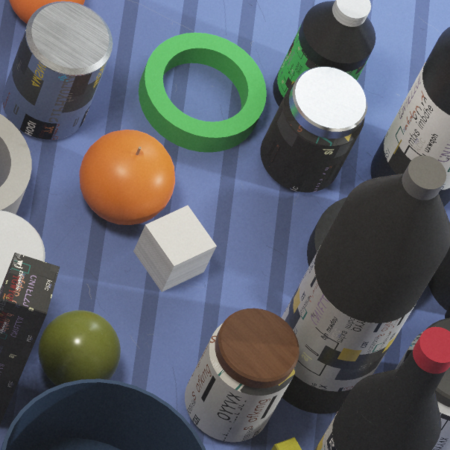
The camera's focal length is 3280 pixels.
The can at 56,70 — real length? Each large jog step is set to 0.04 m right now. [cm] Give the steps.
Distance from the camera ≈ 276.2 cm
Endpoints: (33, 136), (81, 5)
Size in the image = √((81 − 33)² + (136 − 5)²) = 140 px
Physical size = distance from the camera × size in the image ÷ focal length = 276.2 × 140 ÷ 3280 = 11.8 cm
